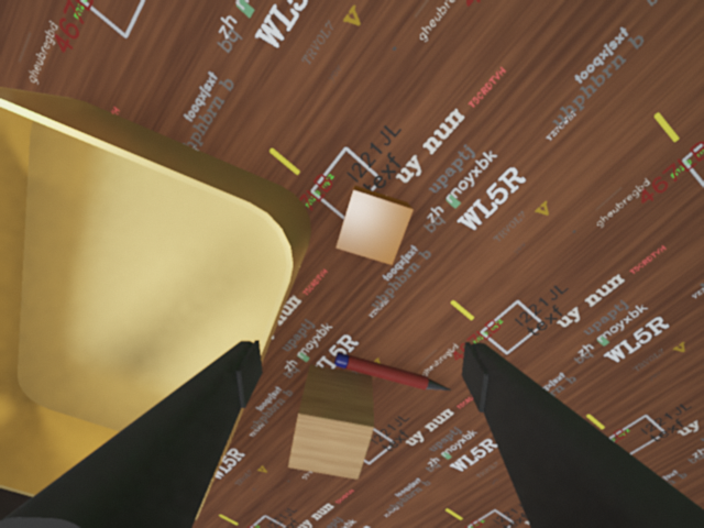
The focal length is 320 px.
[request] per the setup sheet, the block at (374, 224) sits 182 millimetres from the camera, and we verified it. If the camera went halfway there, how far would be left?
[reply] 91 millimetres
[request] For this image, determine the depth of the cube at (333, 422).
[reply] 202 millimetres
